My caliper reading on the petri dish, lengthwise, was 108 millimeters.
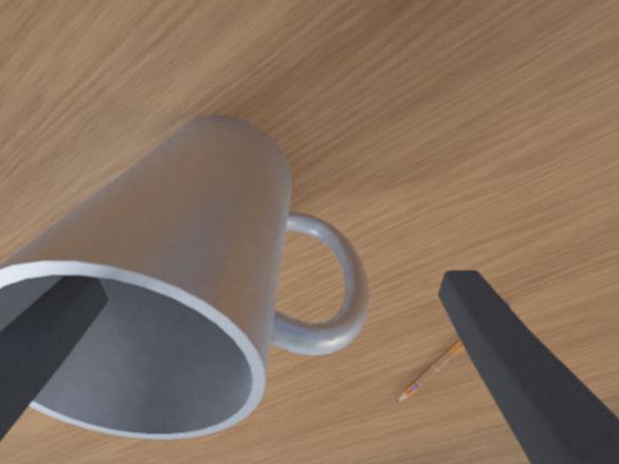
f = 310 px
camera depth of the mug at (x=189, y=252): 67 millimeters.
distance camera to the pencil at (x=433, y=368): 253 millimeters.
